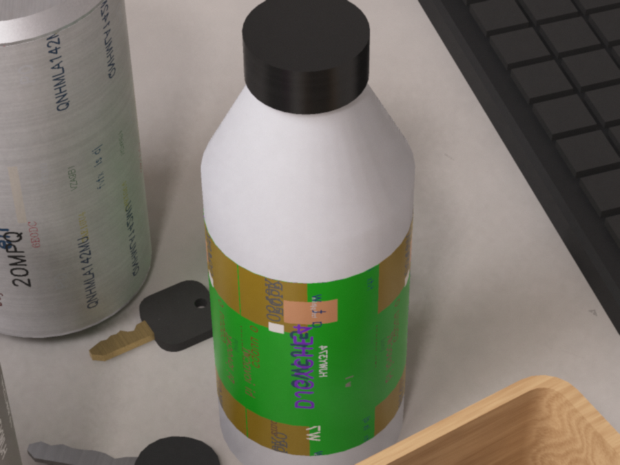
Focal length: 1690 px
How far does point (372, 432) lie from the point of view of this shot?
470 millimetres
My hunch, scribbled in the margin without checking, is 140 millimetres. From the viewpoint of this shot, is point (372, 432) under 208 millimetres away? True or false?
False
